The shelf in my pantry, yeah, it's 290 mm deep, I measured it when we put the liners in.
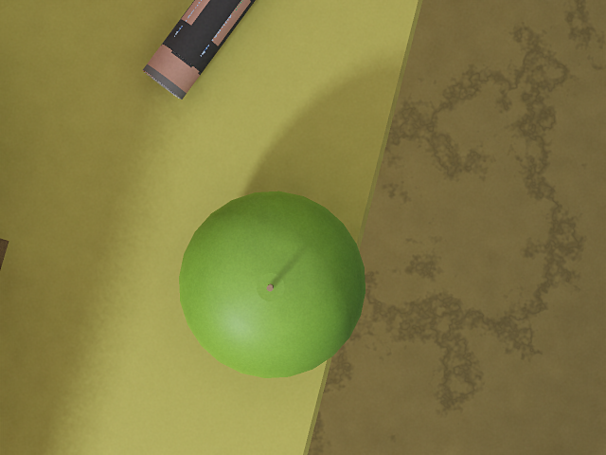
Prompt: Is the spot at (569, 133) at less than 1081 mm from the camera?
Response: no

